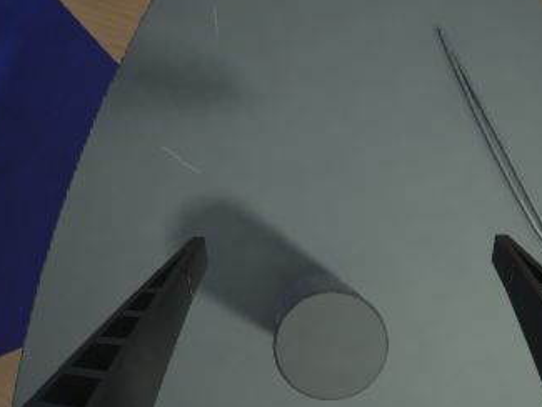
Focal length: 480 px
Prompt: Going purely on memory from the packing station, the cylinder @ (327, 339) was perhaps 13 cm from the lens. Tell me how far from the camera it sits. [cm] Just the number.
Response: 17

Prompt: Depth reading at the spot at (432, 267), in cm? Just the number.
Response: 24.2

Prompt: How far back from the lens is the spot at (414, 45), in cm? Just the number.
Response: 25.1

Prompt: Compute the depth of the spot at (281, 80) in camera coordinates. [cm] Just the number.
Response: 25.2

